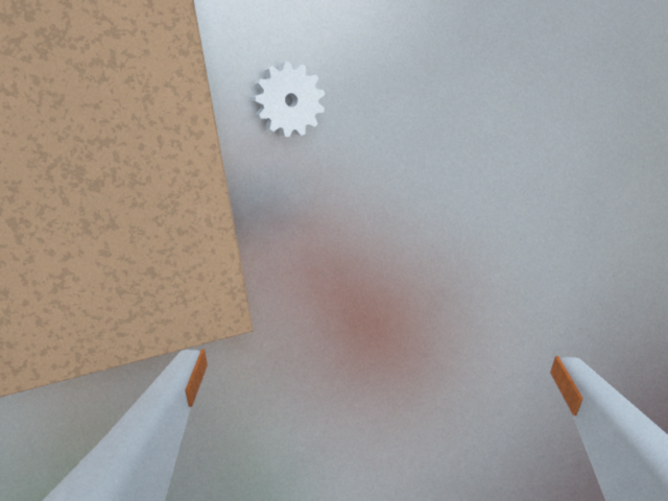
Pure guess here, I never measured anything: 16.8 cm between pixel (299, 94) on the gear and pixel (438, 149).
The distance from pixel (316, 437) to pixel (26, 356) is 14.4 cm.
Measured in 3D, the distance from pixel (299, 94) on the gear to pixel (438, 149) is 7.7 cm.
